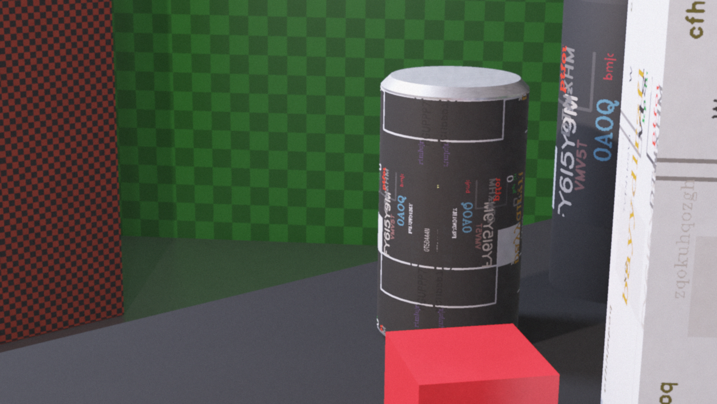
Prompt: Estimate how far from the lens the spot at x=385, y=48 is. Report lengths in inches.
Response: 145.2 in

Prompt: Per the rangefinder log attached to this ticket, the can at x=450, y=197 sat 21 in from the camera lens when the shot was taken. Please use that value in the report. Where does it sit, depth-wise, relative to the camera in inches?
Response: 21 in

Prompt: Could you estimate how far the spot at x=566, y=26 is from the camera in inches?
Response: 24.4 in

